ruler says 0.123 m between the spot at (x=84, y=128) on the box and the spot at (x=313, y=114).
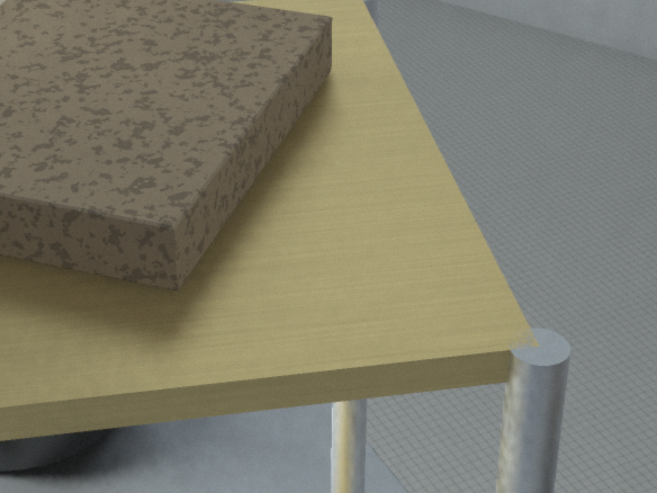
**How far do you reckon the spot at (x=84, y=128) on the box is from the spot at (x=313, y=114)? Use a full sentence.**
The Euclidean distance from the spot at (x=84, y=128) on the box to the spot at (x=313, y=114) measures 0.123 m.

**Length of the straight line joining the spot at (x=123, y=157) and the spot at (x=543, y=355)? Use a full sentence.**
The vector from the spot at (x=123, y=157) to the spot at (x=543, y=355) has a length of 0.19 m.

